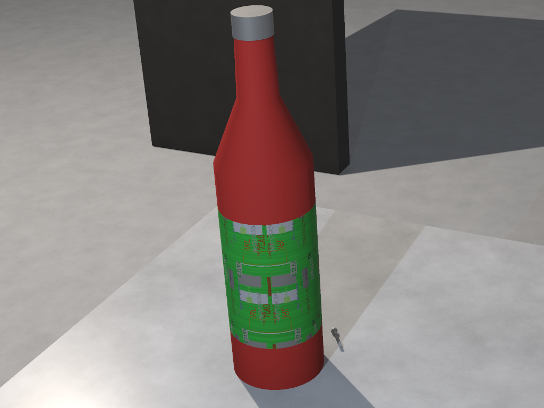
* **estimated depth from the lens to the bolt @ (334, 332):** 88cm
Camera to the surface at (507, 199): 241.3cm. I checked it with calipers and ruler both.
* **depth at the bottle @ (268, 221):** 75.1cm
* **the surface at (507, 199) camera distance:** 241.3cm
